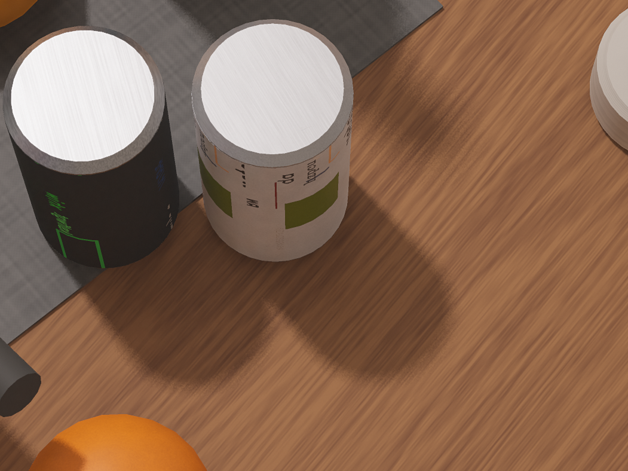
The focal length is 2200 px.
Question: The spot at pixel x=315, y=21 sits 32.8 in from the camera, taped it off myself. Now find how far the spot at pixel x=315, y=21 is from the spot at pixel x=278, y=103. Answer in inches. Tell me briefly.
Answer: 4.9 in

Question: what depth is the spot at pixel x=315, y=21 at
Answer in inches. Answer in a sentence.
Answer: That's 32.8 in.

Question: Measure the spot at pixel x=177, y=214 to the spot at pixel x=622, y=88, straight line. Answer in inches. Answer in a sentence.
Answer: It comes to 6.6 in.

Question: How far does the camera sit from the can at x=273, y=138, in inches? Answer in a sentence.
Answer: That's 28 in.

